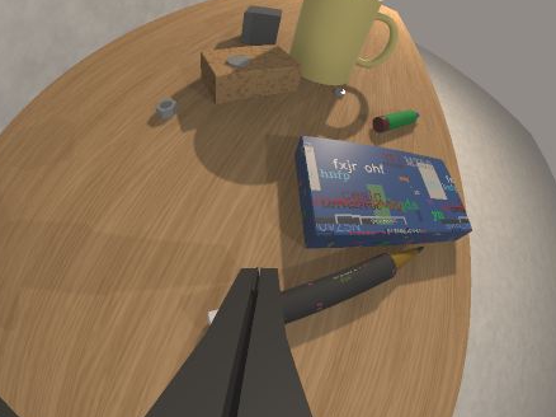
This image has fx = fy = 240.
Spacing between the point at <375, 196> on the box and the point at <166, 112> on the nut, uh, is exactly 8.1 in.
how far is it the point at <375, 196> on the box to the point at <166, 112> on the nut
8.1 in
